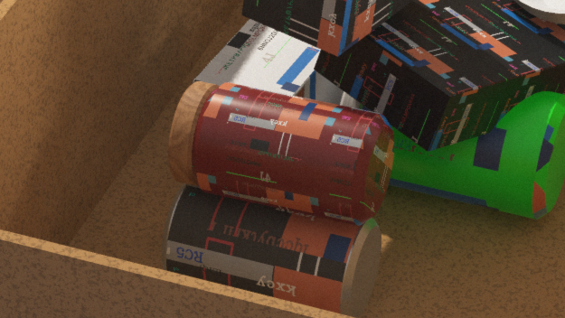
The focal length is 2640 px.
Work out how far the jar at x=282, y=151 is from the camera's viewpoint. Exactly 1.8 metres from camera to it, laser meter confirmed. According to the information above, 1.8 metres.
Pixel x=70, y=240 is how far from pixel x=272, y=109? 0.22 metres
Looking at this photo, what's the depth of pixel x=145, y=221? 1.96 metres.
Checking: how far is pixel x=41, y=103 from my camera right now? The depth is 1.83 metres.
